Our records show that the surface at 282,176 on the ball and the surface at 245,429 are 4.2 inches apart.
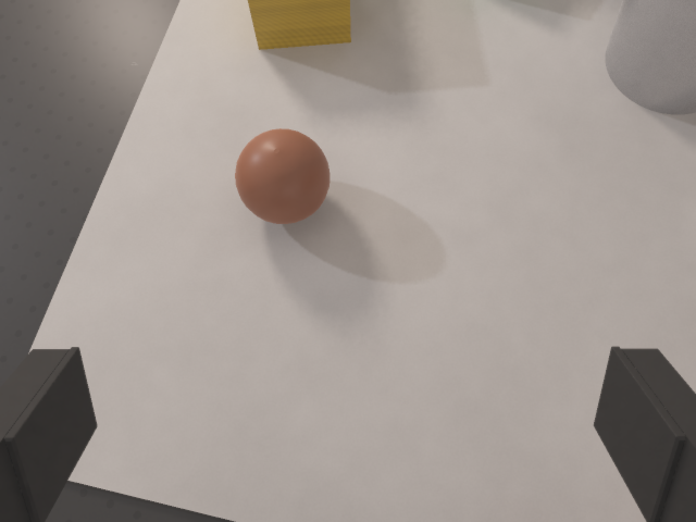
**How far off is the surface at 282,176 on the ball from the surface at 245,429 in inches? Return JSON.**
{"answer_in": 4.2}

